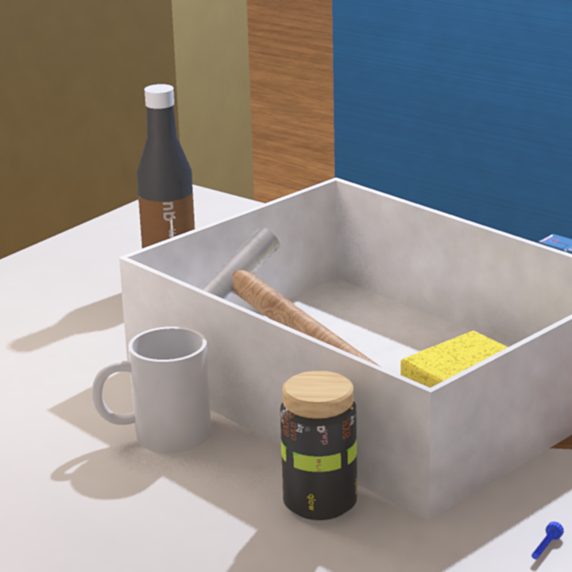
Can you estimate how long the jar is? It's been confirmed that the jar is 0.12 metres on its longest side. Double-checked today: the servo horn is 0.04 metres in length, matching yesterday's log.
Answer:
0.12 metres
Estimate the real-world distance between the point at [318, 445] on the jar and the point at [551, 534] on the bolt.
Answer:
0.2 metres
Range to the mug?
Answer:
1.31 metres
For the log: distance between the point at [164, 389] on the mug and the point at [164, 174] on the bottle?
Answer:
0.34 metres
